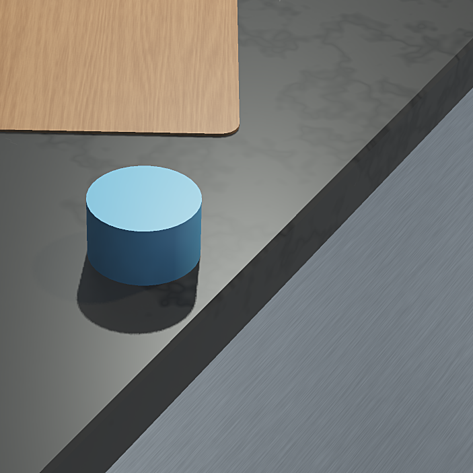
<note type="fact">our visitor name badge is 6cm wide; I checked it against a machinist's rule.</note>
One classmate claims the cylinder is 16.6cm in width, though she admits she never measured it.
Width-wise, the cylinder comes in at 4.2cm.
